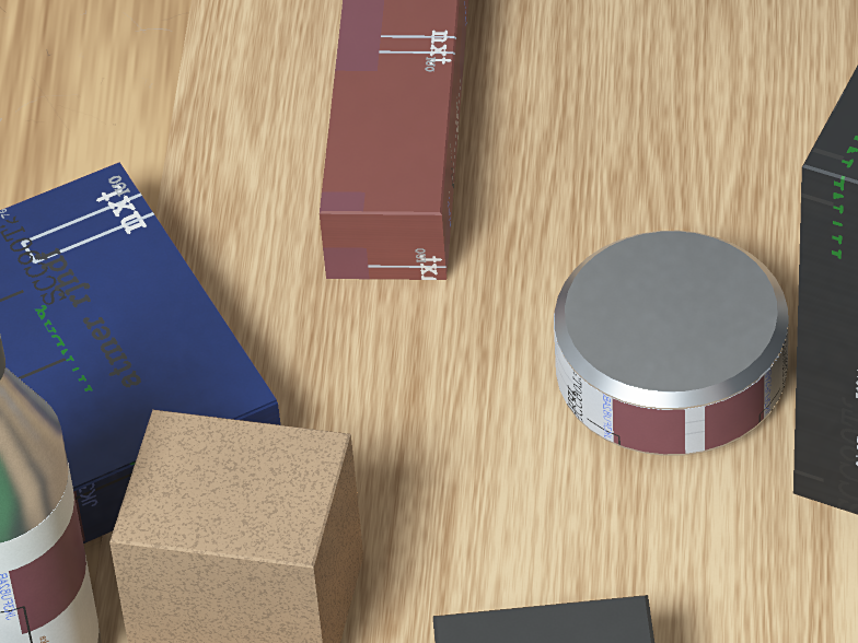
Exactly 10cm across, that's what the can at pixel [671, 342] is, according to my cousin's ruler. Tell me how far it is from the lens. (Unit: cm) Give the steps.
Actual size = 10.0 cm (from the question)
Edges: (555, 343), (787, 343)
Size in pixels = 787 - 555 = 232 px
Focal length: about 3910 px
Depth = focal length * actual size / size in pixels = 3910 * 10.0 / 232 = 168.5 cm
